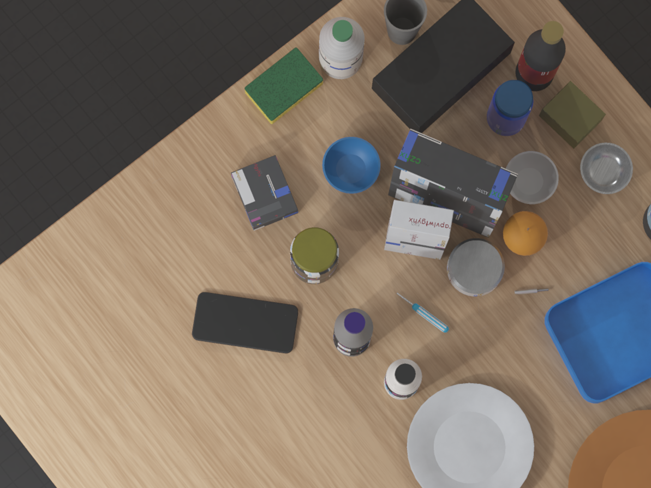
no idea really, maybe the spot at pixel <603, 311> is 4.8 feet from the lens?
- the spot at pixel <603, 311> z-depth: 9.8 feet
